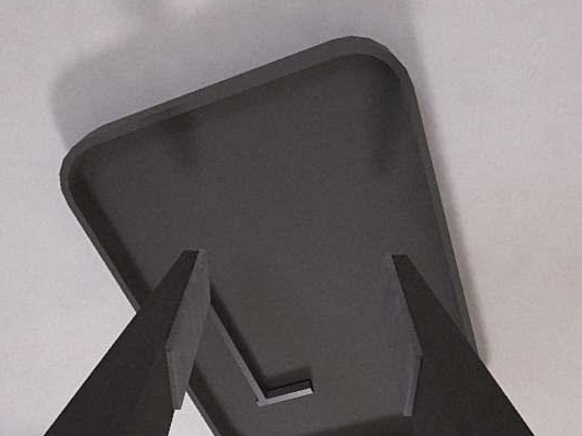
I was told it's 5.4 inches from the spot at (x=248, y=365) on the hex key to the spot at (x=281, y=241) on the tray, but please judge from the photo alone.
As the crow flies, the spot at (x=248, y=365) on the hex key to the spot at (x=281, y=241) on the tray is 1.7 inches.
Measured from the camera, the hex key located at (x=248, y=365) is 5.9 inches away.
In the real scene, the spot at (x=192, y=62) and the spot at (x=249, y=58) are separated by 0.5 inches, point to point.
